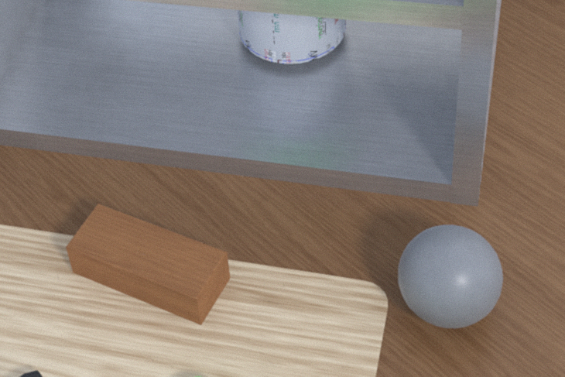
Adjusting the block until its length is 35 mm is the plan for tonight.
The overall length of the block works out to 94 mm.
